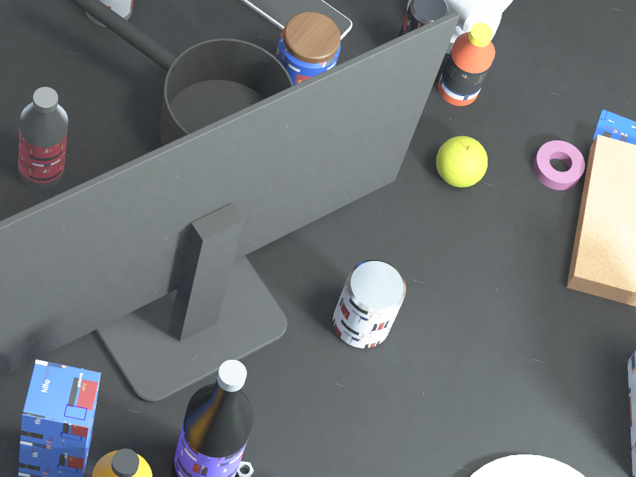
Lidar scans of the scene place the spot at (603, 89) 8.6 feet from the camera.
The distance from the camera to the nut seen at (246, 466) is 7.4 feet.
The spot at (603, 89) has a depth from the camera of 8.6 feet.
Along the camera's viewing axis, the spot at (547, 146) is 8.3 feet out.
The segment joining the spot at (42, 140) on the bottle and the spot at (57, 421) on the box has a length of 1.4 feet.
